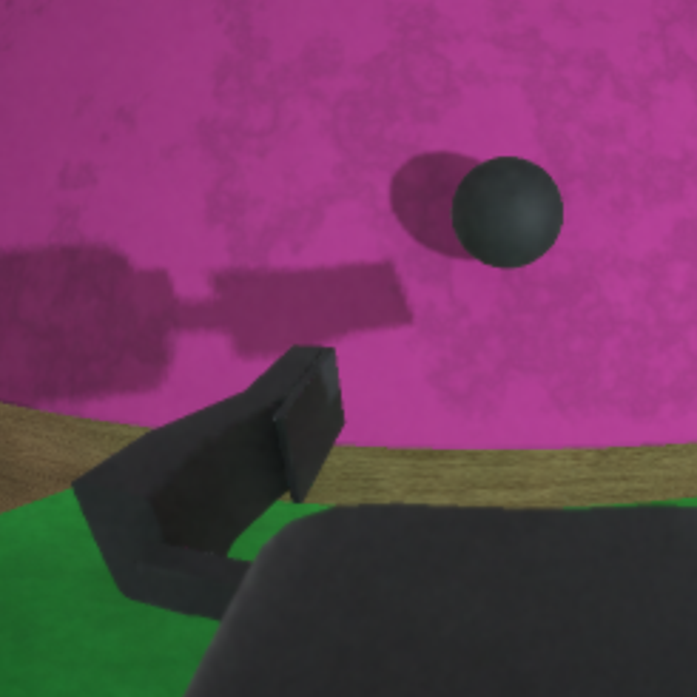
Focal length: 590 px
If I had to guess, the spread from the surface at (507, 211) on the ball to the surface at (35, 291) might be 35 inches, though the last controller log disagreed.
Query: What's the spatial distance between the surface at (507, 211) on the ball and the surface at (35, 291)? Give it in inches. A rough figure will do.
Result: 8 inches
